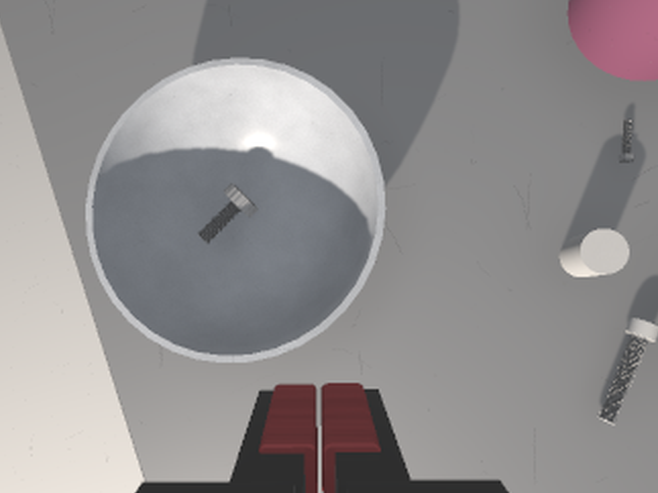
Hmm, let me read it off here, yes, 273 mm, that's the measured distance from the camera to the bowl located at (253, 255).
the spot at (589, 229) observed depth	263 mm.
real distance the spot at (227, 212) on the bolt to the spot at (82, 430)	1210 mm.
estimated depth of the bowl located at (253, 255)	273 mm.
